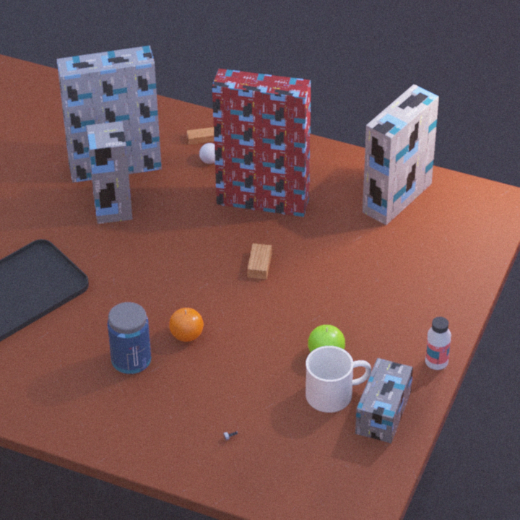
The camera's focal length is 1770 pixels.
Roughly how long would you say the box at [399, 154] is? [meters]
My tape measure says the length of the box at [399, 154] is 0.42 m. According to the information above, 0.42 m.
